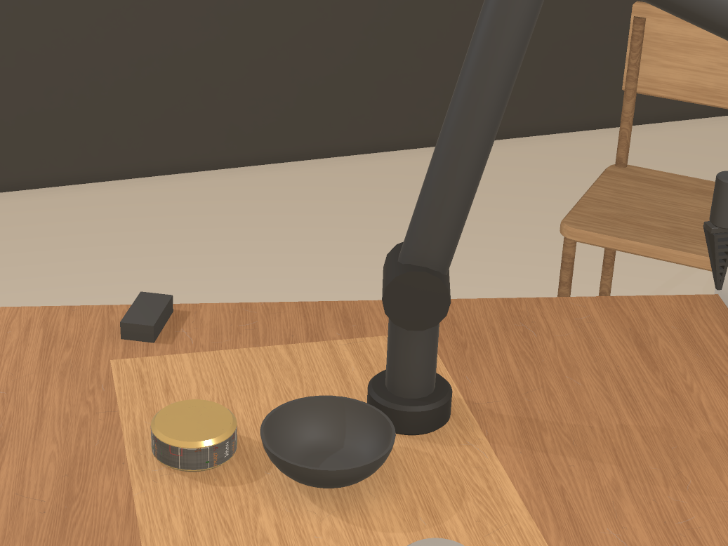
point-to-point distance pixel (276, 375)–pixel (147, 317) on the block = 17 centimetres
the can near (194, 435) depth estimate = 137 centimetres
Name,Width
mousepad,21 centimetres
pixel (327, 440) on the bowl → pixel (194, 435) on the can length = 14 centimetres
